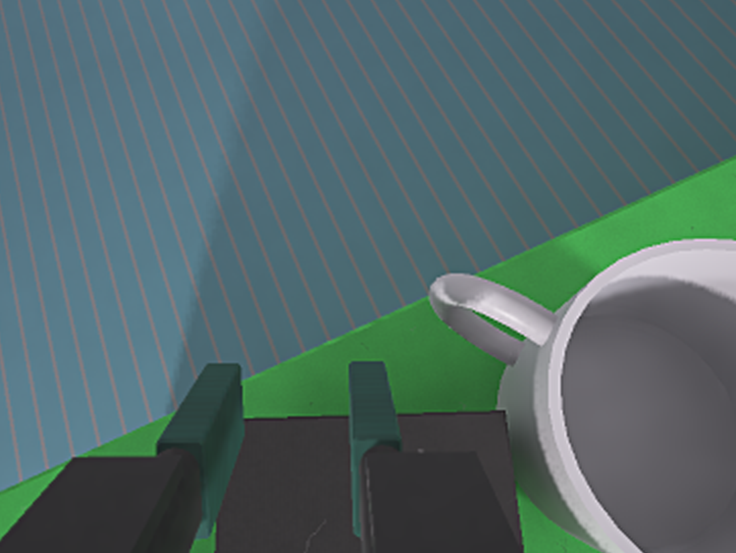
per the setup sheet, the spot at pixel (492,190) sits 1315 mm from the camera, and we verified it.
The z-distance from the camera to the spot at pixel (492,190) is 1315 mm.
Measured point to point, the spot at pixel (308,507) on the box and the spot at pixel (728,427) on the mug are 215 mm apart.
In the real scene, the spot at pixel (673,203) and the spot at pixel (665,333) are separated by 81 mm, point to point.
